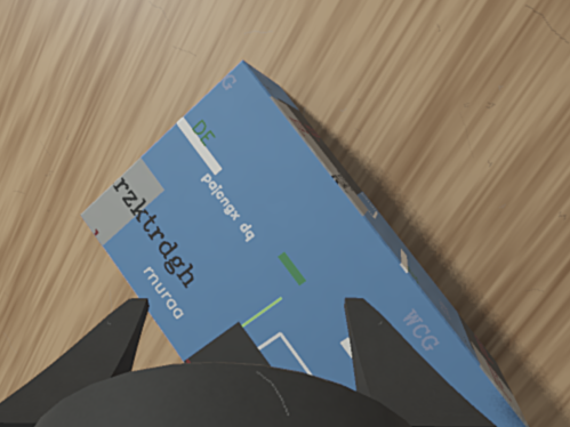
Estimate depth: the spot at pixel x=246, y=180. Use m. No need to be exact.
Around 0.21 metres.
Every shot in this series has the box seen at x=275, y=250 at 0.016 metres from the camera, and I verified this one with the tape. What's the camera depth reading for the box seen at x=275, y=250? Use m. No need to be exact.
About 0.21 metres, going by the photo. Is 0.016 metres a typo?
